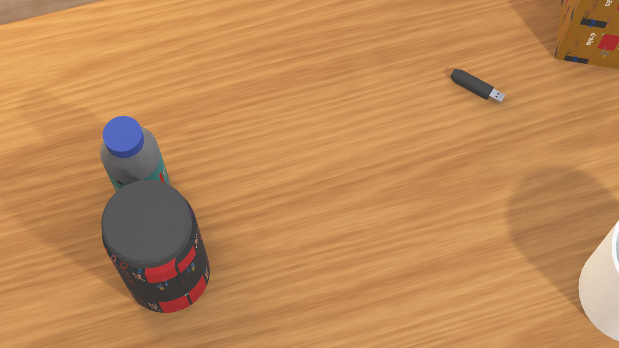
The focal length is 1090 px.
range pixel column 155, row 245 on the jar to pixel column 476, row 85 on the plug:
340 mm
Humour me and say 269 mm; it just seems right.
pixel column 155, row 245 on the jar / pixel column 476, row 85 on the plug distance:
340 mm
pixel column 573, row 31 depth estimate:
932 mm
